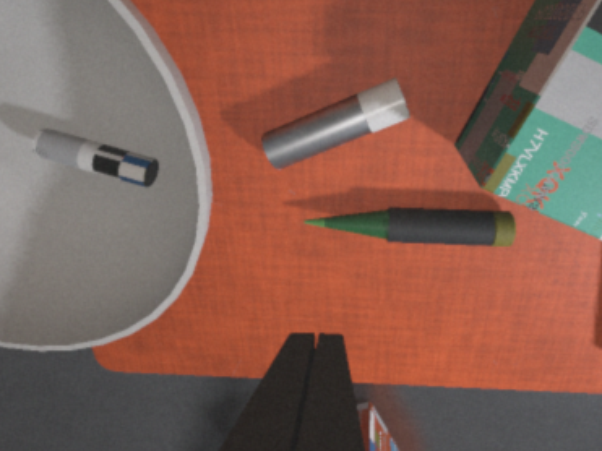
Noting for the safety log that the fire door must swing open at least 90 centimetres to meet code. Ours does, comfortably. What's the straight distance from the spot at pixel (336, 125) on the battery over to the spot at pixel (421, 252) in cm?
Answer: Somewhere around 8.7 centimetres.
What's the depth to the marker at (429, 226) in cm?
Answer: 18.2 centimetres, roughly.
